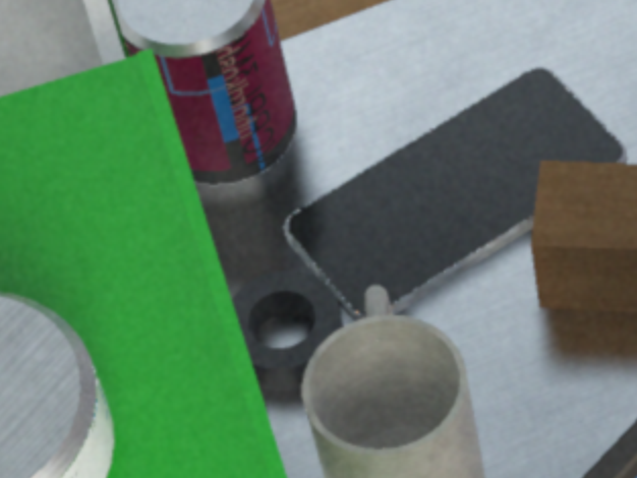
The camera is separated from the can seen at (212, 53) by 131.1 cm.
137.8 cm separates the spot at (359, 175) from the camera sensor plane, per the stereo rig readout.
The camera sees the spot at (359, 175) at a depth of 137.8 cm.
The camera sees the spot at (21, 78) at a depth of 112 cm.
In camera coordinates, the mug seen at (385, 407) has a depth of 128.3 cm.
